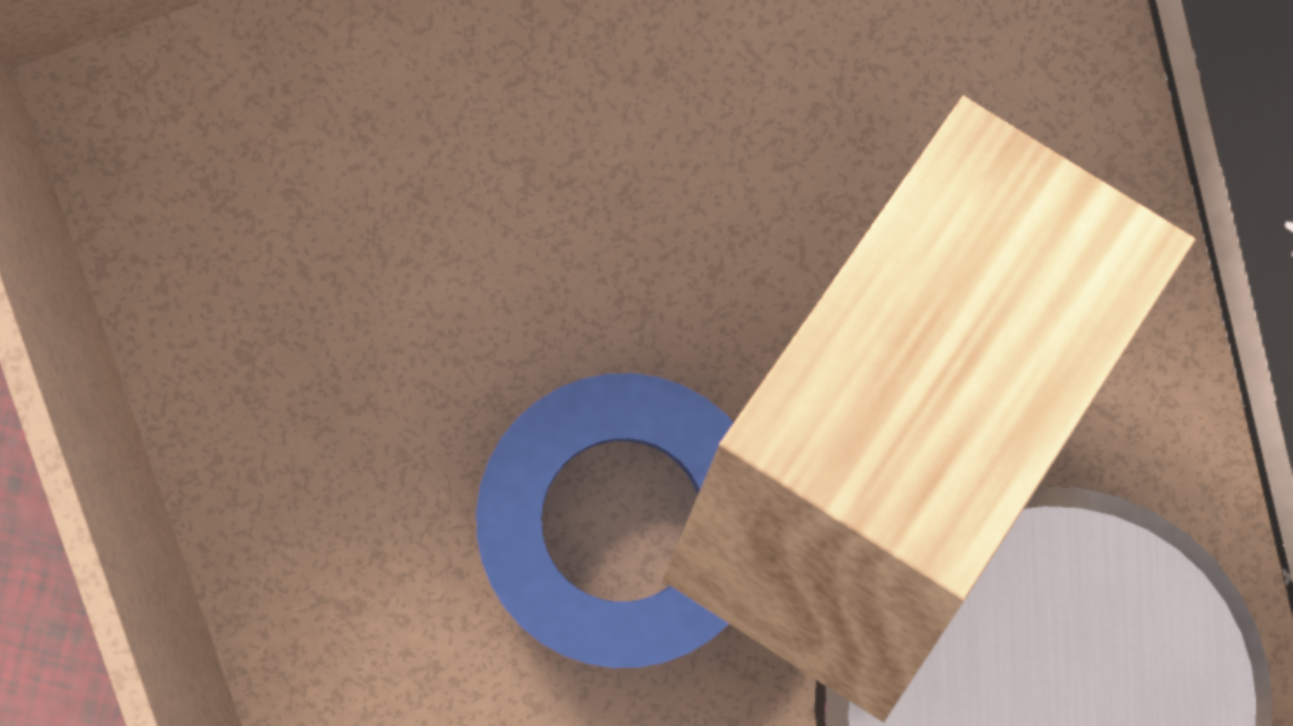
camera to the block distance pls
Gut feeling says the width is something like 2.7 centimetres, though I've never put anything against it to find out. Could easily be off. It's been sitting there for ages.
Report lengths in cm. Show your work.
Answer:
Actual size ≈ 4.8 cm
Endpoints: (801, 327), (1040, 481)
Size in the image = √((1040 − 801)² + (481 − 327)²) = 284 px
Focal length ≈ 3210 px
Depth = focal length × actual size ÷ size in the image = 3210 × 4.8 ÷ 284 = 54.3 cm
